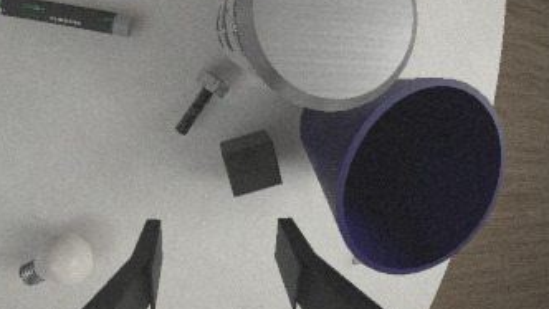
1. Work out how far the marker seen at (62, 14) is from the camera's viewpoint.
About 7.2 in.
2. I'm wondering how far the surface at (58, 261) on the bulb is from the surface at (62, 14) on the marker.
About 5.9 in.
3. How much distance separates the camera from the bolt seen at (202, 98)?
About 8.4 in.
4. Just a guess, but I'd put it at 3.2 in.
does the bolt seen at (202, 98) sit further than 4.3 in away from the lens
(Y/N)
Y.
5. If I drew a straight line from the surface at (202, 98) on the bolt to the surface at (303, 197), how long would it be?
About 3.8 in.
